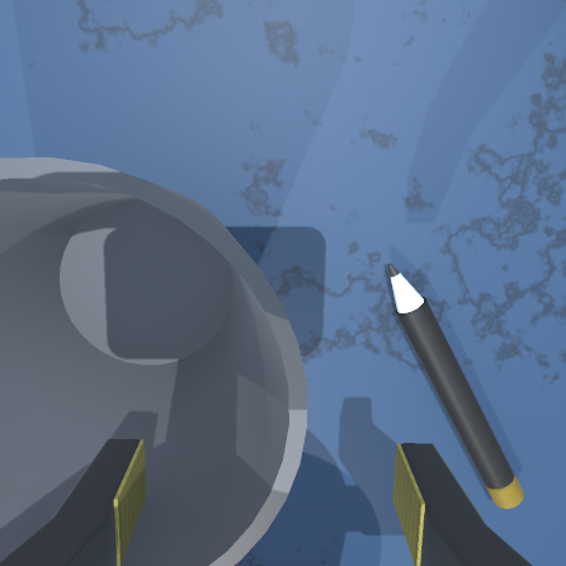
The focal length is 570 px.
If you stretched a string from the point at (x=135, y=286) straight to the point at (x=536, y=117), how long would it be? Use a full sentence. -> The distance from the point at (x=135, y=286) to the point at (x=536, y=117) is 12.9 centimeters.
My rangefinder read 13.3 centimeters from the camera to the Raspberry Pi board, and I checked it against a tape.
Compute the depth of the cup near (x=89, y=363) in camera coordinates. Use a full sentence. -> Along the camera's viewing axis, the cup near (x=89, y=363) is 16.7 centimeters out.
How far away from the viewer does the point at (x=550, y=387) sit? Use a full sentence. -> The point at (x=550, y=387) has a depth from the camera of 18.9 centimeters.
